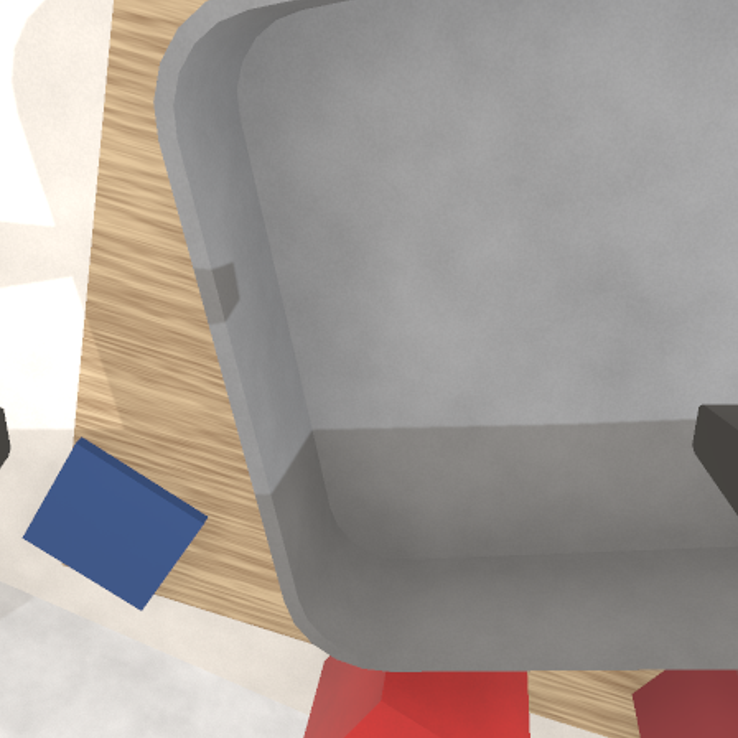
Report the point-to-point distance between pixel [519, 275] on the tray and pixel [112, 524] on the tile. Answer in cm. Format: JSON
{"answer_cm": 17.5}
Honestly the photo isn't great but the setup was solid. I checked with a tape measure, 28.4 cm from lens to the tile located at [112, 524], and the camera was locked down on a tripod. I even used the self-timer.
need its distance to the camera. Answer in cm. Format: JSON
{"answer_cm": 28.4}
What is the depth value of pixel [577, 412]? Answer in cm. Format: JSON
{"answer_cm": 23.7}
